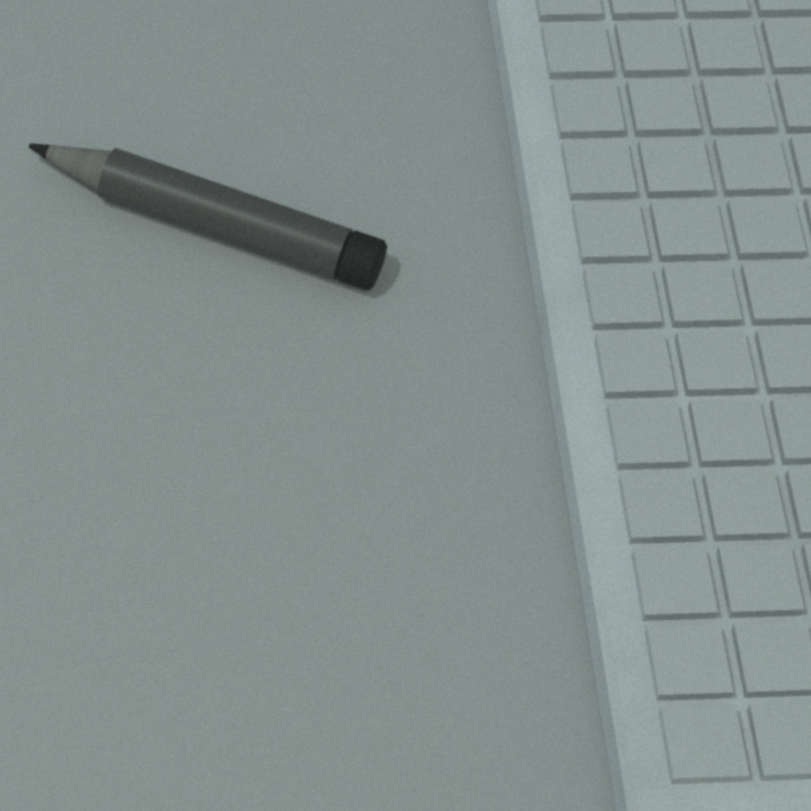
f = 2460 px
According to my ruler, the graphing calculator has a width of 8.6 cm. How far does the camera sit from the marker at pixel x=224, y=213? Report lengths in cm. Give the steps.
True span ≈ 1.3 cm
Opposite edges: (197, 230), (214, 181)
Span in pixels = √((214 - 197)² + (230 - 181)²) = 52 px
Depth = focal length · true span / span in pixels = 2460 · 1.3 / 52 = 61.5 cm
